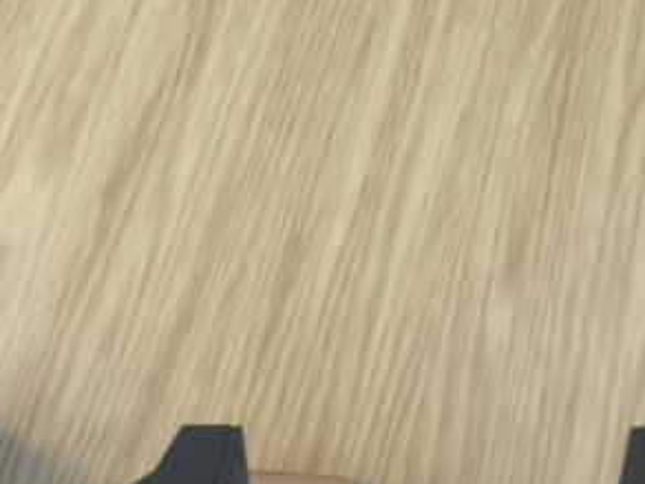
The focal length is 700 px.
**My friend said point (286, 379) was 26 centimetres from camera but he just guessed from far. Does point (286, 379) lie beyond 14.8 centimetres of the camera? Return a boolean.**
true

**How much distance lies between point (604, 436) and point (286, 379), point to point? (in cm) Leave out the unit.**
9.8

